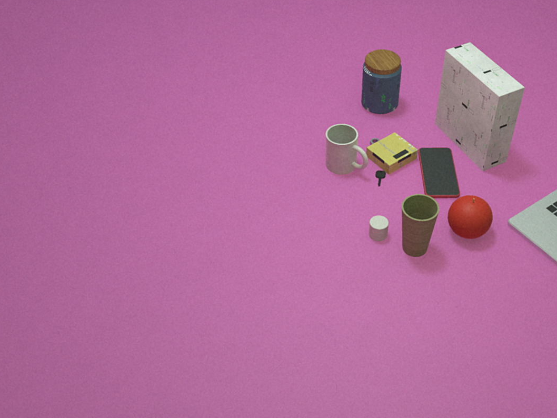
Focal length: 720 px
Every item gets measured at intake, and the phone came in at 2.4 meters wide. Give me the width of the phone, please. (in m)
Roughly 0.07 meters. The 2.4 meters figure must have the wrong number or unit.

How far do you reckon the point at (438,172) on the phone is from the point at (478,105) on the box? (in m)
0.16 meters

